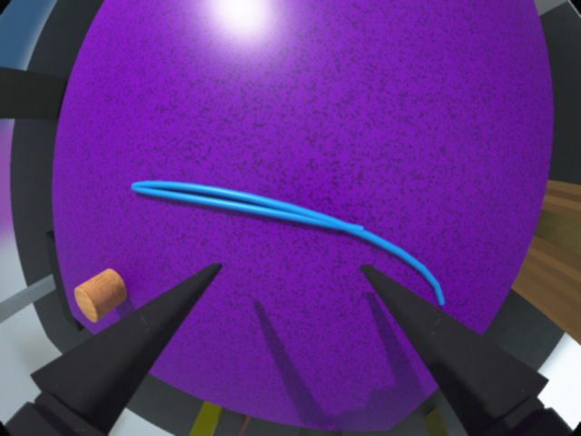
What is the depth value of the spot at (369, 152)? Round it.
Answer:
6 in
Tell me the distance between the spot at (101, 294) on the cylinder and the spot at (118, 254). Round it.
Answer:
2 in
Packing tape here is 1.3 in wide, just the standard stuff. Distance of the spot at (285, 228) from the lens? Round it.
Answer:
7 in
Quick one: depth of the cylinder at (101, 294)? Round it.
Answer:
6 in
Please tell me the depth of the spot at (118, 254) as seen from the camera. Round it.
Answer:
8 in
